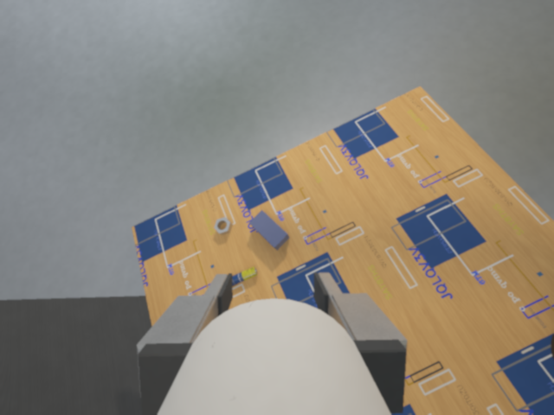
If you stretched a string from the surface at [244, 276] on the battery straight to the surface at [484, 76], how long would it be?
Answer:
My estimate is 173.4 centimetres.
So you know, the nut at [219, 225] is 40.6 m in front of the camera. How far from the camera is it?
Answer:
I think there's been a mix-up: it looks like 40.6 centimetres, not 40.6 m.
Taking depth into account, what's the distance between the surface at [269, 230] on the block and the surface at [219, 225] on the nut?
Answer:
Estimated: 9.7 centimetres.
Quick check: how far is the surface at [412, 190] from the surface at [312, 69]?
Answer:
It's about 142.7 centimetres.
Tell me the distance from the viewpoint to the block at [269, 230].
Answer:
Close to 36.8 centimetres.
